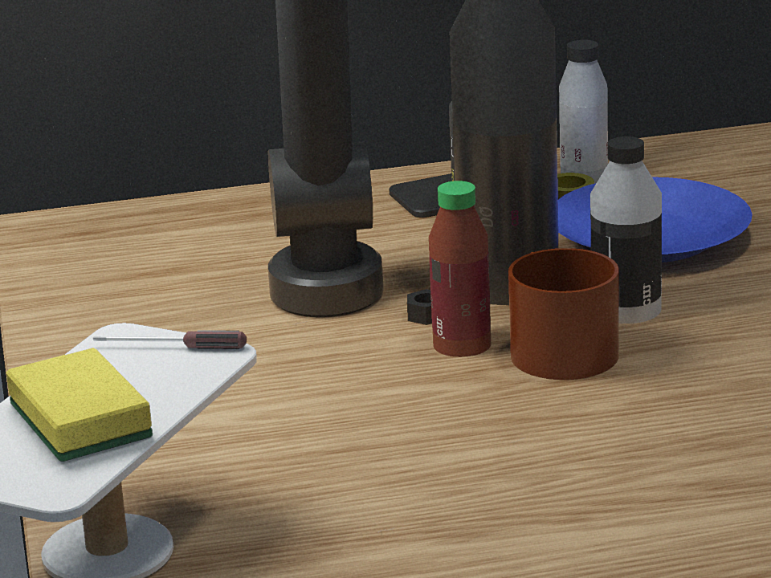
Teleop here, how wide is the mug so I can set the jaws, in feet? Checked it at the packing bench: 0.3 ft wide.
0.3 ft.
